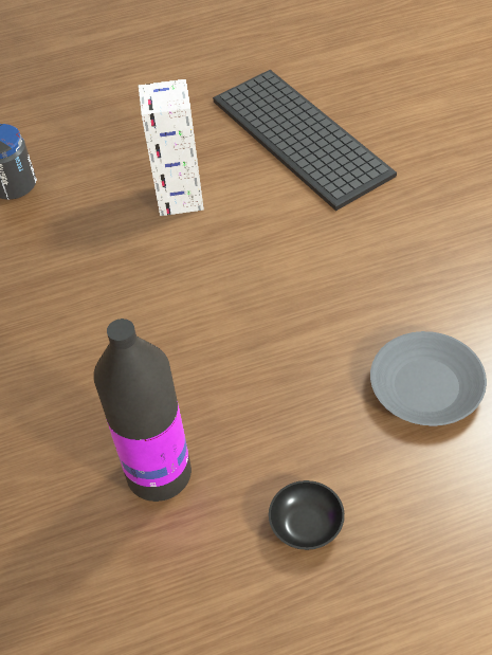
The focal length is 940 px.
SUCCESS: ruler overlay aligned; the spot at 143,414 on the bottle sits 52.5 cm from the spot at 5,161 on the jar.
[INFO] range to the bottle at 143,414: 86.1 cm.
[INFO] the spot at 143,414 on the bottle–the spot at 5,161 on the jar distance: 52.5 cm.
